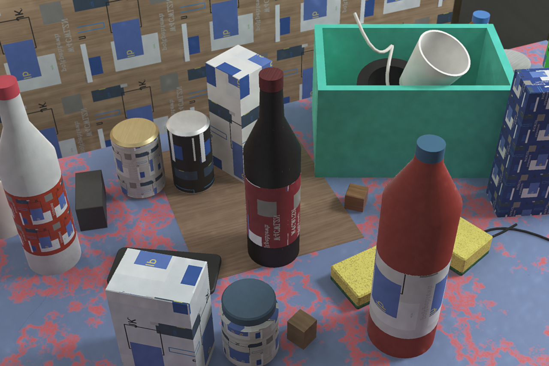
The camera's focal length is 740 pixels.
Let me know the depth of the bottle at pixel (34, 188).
Roughly 94.8cm.
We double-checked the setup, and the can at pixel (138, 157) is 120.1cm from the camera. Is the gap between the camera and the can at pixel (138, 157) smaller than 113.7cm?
No
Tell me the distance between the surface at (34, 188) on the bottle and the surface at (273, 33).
Straight line: 93.7cm.
